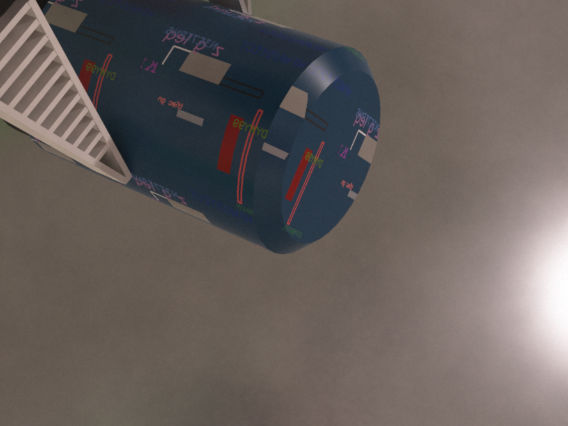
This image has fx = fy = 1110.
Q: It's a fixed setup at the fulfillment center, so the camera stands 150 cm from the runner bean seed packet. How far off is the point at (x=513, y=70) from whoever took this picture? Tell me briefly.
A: The point at (x=513, y=70) sits about 132.4 cm away.
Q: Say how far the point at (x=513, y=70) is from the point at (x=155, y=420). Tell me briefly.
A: Just about 58.4 cm.
